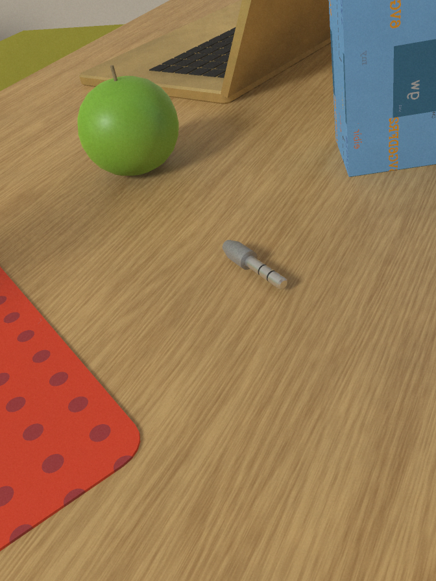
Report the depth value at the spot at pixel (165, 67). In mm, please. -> Around 596 millimetres.
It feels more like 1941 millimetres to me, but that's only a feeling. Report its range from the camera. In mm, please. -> Around 596 millimetres.
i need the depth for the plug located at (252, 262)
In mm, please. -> Around 303 millimetres.
